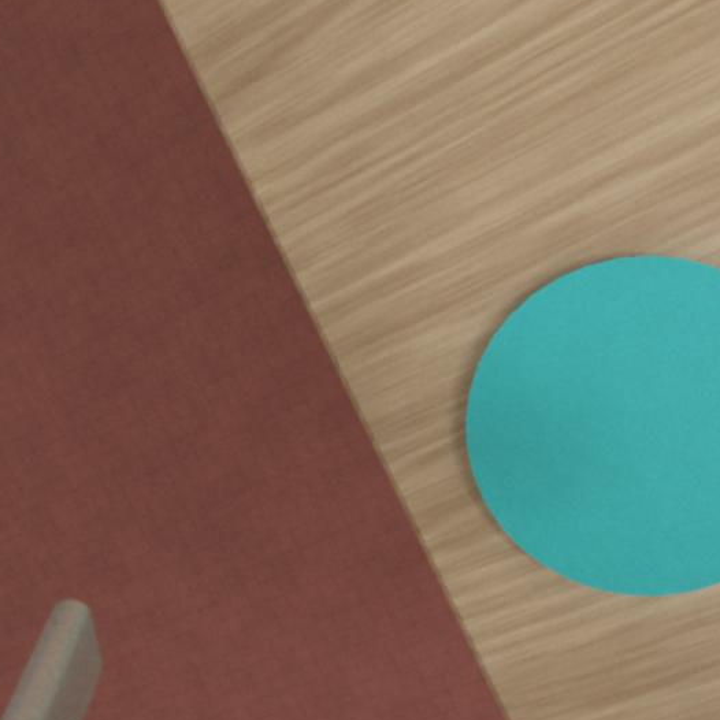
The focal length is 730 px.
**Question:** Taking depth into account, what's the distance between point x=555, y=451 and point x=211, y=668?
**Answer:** The distance is about 1232 millimetres.

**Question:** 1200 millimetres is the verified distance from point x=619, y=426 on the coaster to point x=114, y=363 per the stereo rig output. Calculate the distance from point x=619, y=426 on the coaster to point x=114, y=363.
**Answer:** Straight line: 1200 millimetres.

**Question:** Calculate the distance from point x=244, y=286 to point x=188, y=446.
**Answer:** I get 299 millimetres.

